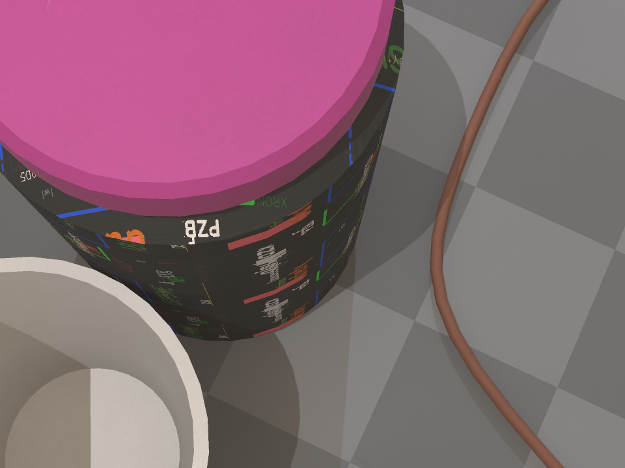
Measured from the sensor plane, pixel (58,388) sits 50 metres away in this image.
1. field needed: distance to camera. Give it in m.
Roughly 0.298 metres. The 50 metres figure must have the wrong number or unit.
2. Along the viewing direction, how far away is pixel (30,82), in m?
0.162 metres.
